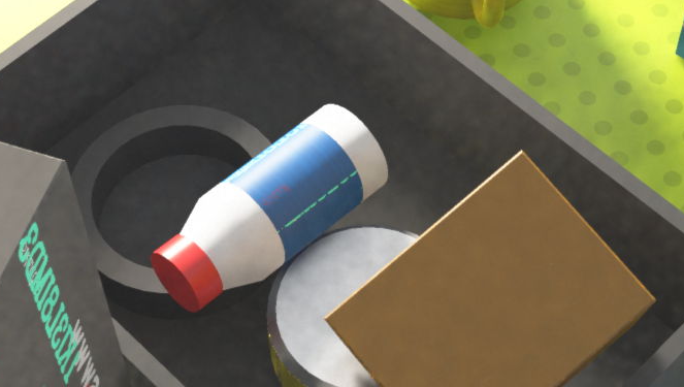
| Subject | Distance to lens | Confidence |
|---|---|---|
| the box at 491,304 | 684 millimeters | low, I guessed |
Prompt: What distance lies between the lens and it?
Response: approximately 567 millimeters

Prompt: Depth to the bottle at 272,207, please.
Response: approximately 661 millimeters

